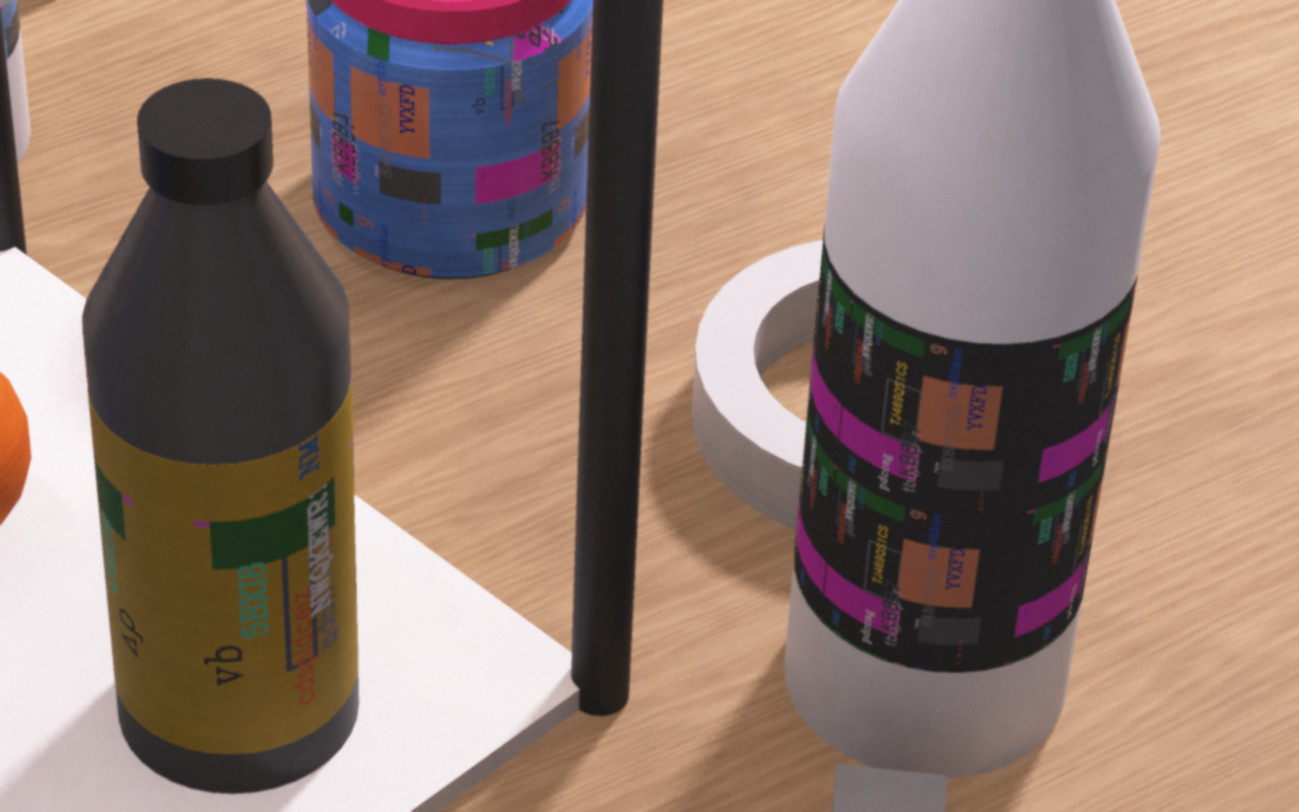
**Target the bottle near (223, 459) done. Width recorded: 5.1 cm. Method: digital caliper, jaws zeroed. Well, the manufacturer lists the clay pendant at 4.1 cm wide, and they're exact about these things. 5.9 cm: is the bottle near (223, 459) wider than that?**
No

